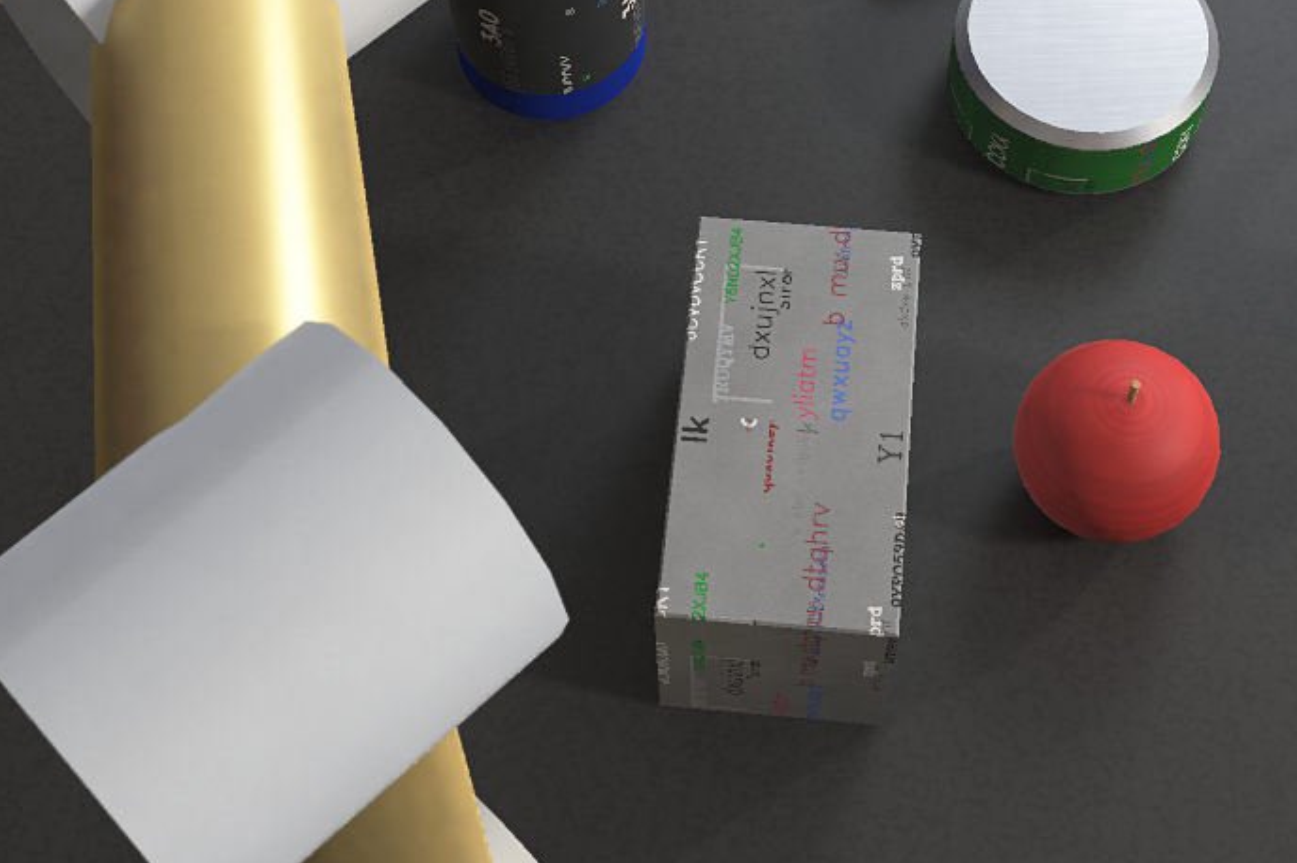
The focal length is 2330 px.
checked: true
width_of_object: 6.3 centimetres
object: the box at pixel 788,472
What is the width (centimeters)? 6.3cm
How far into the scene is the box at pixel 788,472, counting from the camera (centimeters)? 62.9cm
